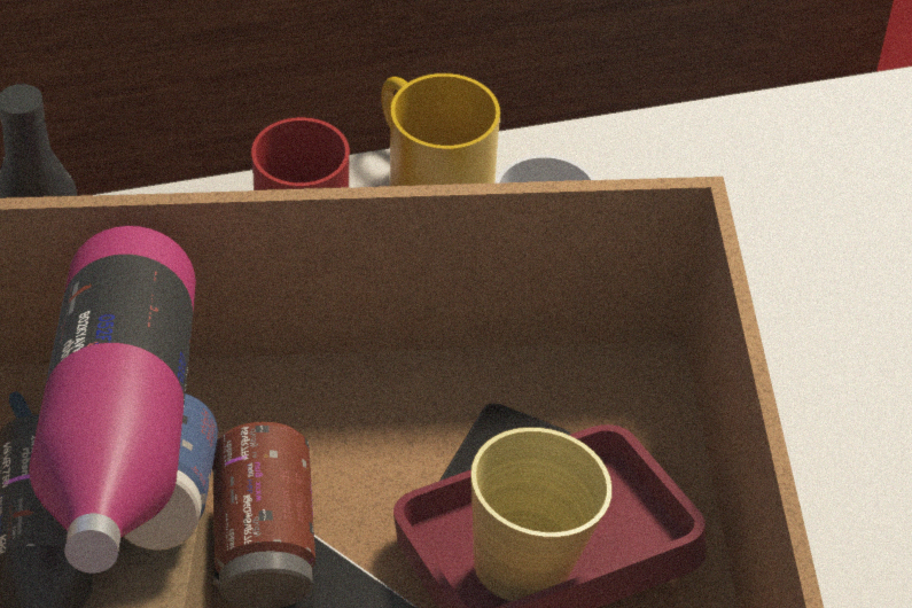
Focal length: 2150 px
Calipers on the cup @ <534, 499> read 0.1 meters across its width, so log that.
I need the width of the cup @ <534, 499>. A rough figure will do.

It's 0.1 meters.

